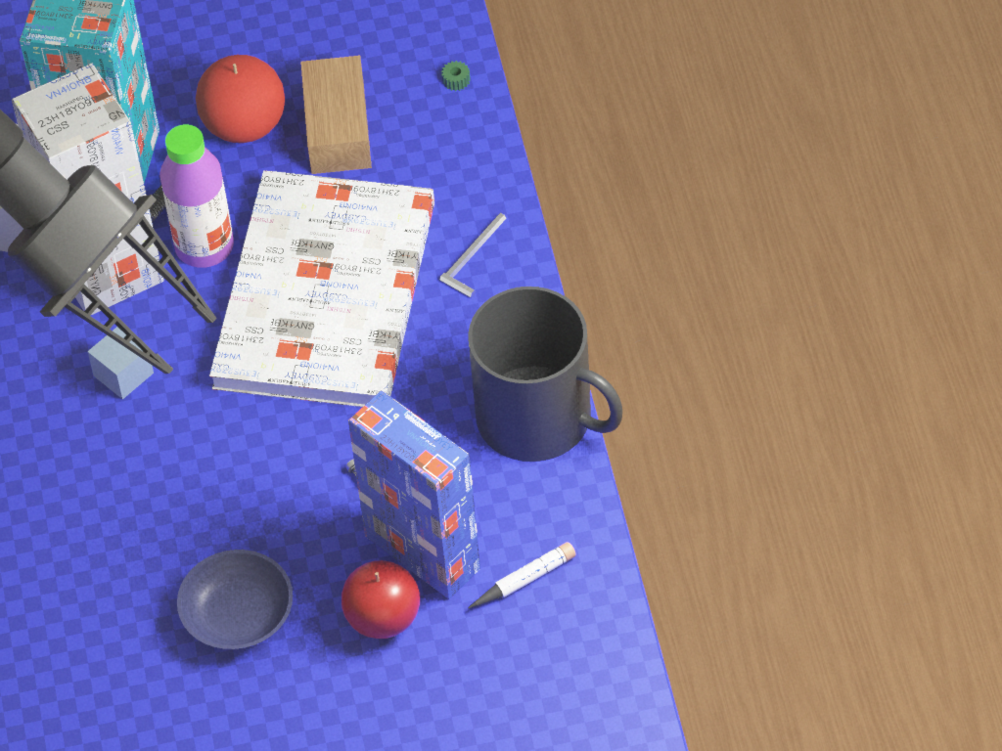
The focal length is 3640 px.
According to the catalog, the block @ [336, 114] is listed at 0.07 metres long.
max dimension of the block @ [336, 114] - 0.07 metres
